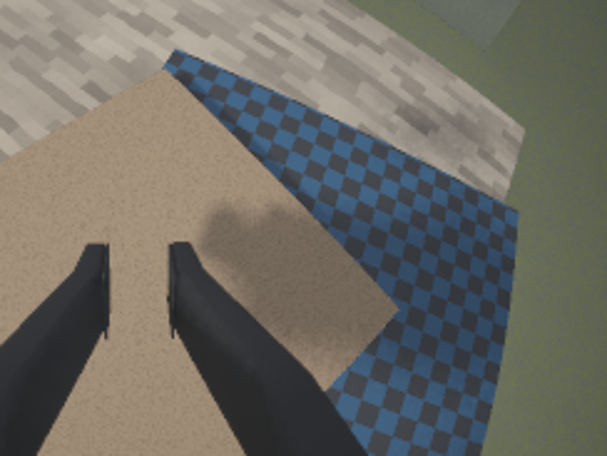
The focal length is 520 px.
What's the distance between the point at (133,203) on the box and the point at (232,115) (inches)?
Taking depth into account, the point at (133,203) on the box and the point at (232,115) are 3.9 in apart.

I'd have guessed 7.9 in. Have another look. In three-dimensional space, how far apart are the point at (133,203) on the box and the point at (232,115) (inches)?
The point at (133,203) on the box and the point at (232,115) are 3.9 in apart.

